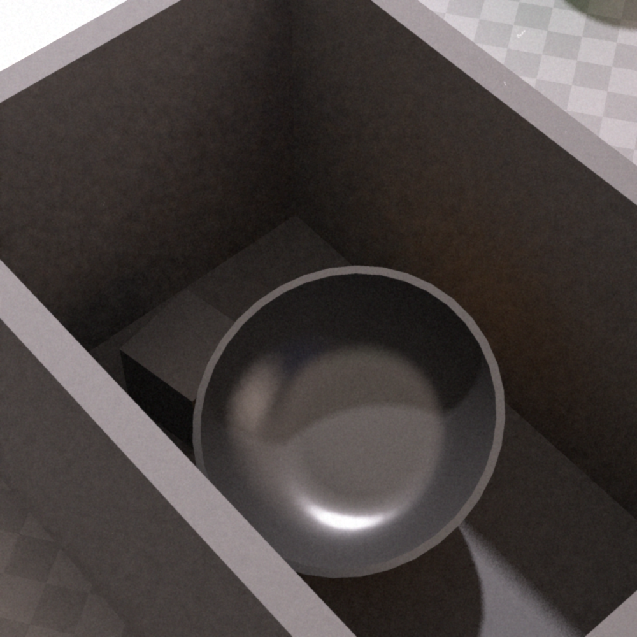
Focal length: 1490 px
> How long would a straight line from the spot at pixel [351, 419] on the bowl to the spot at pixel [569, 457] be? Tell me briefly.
approx 0.125 m
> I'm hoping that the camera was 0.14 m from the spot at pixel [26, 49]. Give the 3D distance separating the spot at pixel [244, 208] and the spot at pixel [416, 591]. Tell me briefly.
About 0.193 m, straight-line.
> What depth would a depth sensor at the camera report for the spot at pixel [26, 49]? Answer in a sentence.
It's roughly 0.784 m from the lens.
